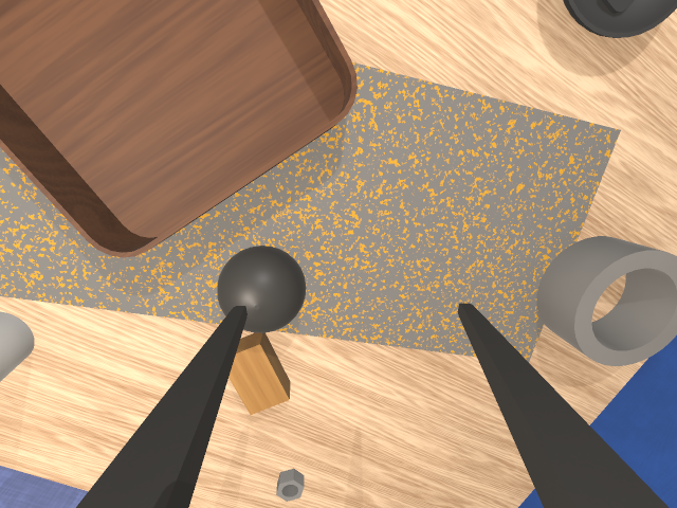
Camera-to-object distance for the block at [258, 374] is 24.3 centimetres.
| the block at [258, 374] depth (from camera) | 24.3 centimetres |
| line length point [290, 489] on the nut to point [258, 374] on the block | 13.4 centimetres |
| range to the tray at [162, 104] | 20.5 centimetres |
